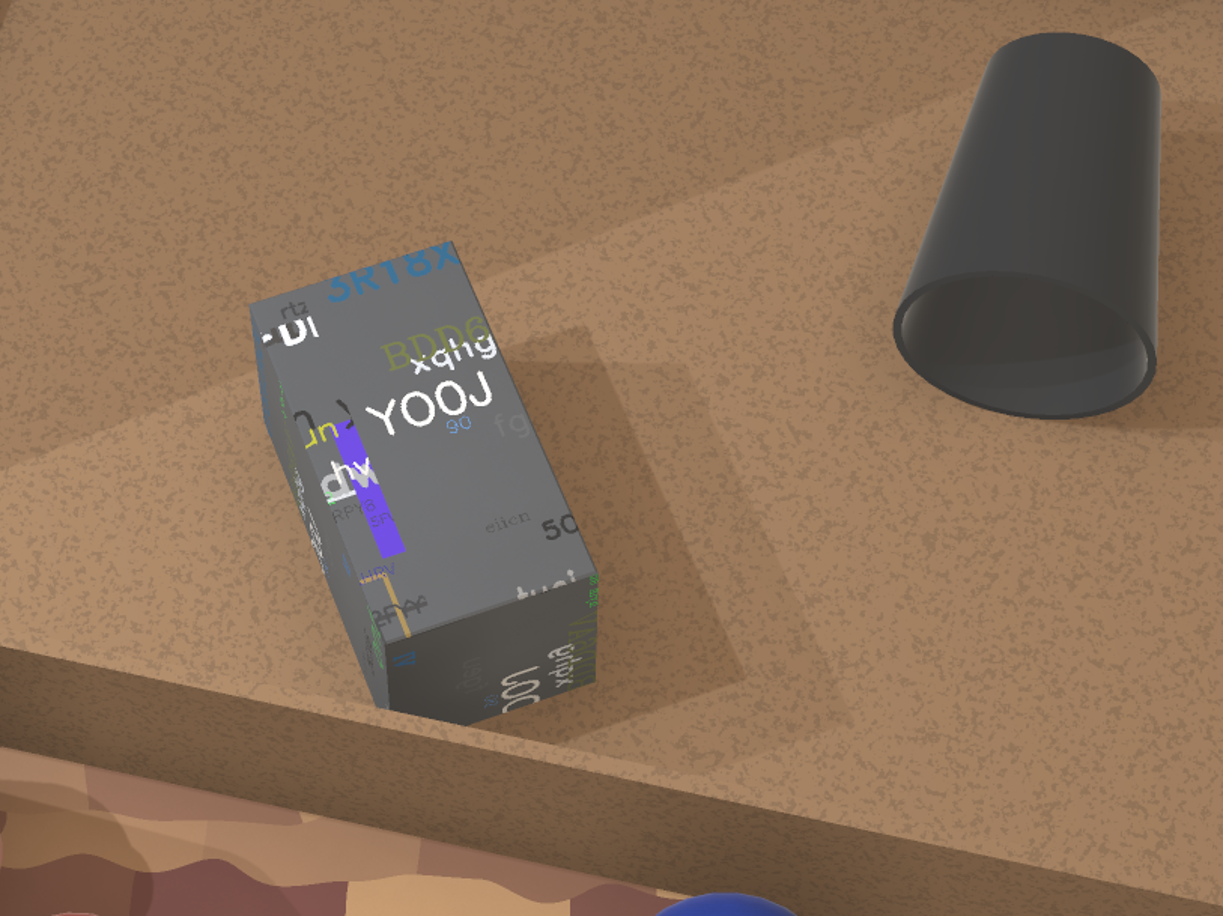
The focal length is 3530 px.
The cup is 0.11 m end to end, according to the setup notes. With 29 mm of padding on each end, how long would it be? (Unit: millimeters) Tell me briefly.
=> That comes to 168 mm.
